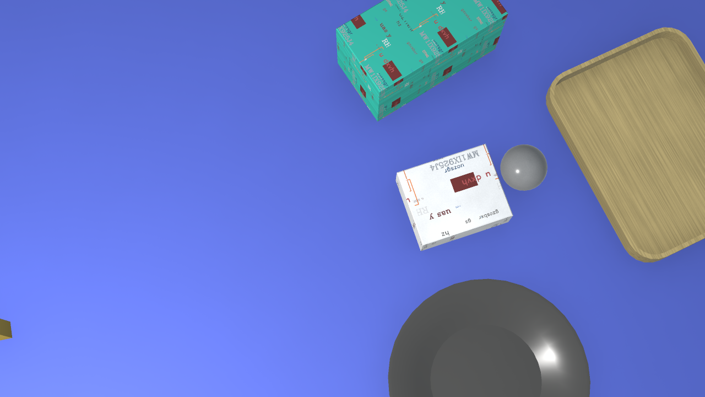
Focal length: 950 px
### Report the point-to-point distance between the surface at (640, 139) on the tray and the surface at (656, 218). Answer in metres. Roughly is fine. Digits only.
0.07

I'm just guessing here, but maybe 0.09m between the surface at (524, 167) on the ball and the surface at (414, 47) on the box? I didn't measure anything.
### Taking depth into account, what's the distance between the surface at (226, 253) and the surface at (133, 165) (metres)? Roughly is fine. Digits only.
0.12

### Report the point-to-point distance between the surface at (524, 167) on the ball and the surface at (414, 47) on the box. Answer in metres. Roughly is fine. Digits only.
0.14

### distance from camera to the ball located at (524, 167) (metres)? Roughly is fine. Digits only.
0.79

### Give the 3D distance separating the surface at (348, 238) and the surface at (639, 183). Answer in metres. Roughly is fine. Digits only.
0.26

